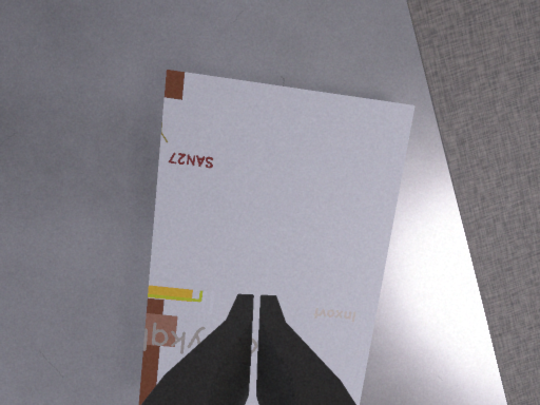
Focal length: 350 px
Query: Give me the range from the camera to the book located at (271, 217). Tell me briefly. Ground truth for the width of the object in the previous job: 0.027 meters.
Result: The camera is separated from the book located at (271, 217) by 0.2 meters.
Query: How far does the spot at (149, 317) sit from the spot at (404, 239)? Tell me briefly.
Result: As the crow flies, the spot at (404, 239) to the spot at (149, 317) is 0.17 meters.
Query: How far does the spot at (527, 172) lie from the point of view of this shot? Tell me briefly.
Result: The spot at (527, 172) sits 1.04 meters from the camera.
